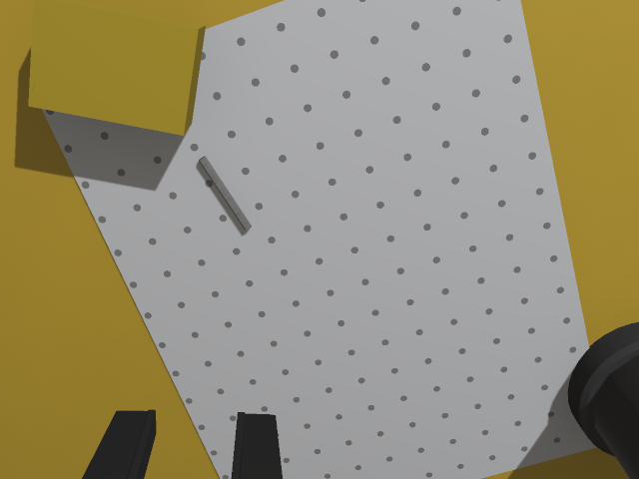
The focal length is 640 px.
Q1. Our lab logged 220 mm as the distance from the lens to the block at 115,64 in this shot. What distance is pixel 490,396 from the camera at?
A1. 306 mm.

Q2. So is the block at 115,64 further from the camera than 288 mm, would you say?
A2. No.

